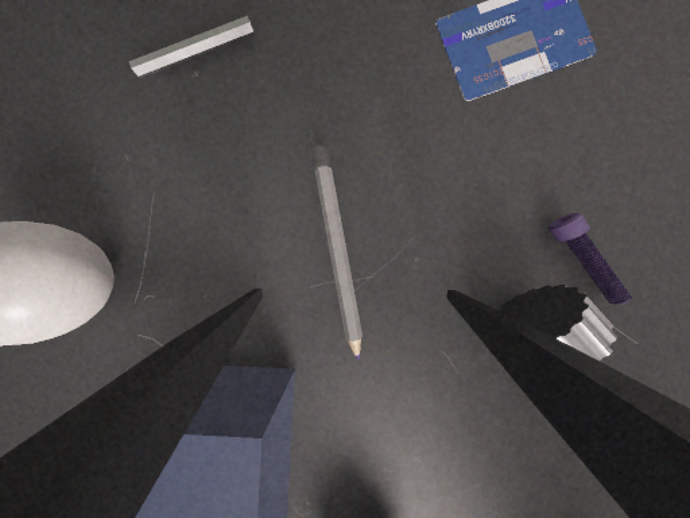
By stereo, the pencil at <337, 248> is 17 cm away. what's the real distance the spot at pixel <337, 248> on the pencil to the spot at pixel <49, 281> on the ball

About 15.9 cm.

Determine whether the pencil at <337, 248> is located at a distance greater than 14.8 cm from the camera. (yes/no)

Yes.

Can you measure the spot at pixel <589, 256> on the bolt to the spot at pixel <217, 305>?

About 26.7 cm.

